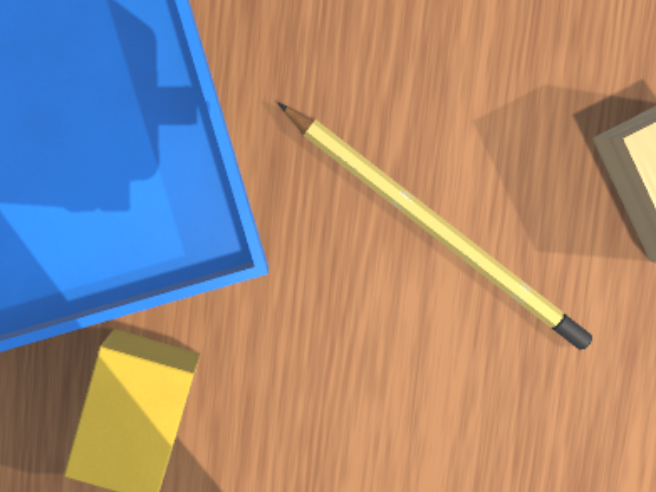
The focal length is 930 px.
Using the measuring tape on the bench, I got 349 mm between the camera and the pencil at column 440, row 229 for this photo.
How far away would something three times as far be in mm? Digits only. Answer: 1047
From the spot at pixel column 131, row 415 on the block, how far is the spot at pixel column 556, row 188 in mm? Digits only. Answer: 178
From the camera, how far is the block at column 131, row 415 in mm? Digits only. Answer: 326
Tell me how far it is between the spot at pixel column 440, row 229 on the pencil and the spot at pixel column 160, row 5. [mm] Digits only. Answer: 132
